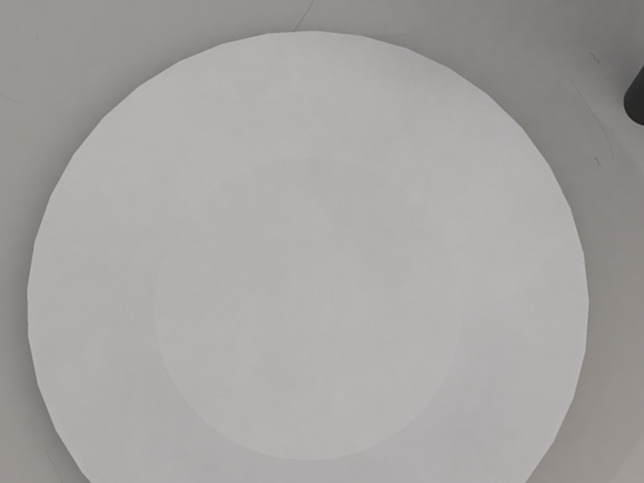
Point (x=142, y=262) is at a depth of 51.9 cm.
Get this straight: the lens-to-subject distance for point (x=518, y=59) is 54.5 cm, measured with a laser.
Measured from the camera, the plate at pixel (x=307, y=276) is 52.1 cm away.
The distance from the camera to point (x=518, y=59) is 54.5 cm.
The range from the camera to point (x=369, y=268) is 52.2 cm.
